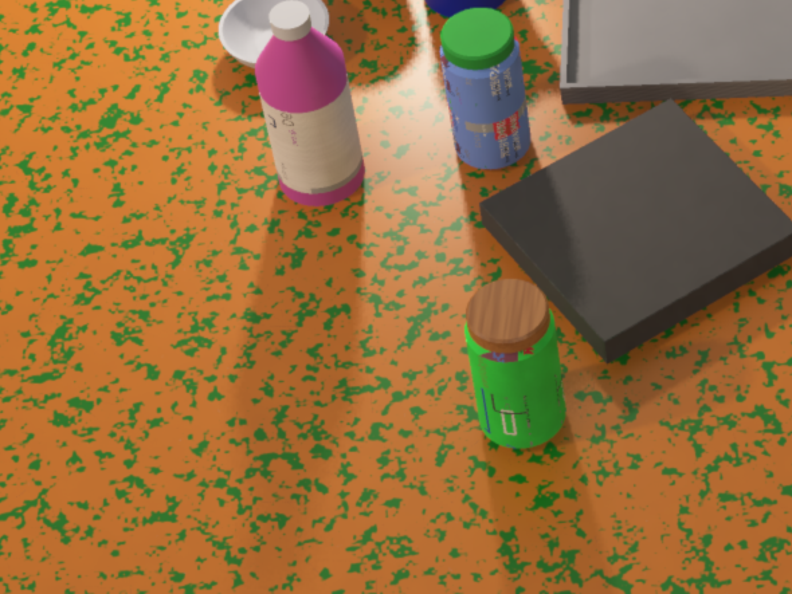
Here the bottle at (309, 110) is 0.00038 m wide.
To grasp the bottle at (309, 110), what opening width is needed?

Roughly 0.07 m. The 0.00038 m figure must have the wrong number or unit.

